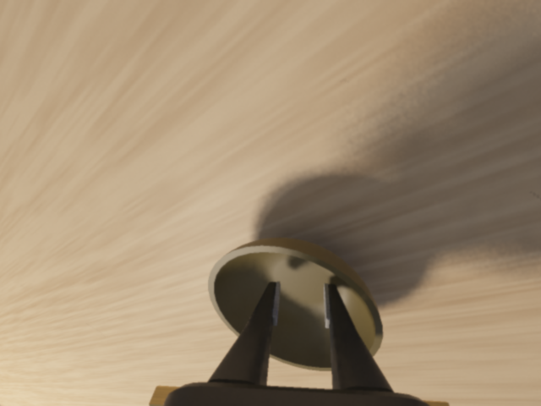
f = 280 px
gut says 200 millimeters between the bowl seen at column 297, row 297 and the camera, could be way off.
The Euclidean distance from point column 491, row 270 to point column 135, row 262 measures 200 millimeters.
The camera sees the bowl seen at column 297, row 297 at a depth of 150 millimeters.
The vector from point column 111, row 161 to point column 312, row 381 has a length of 192 millimeters.
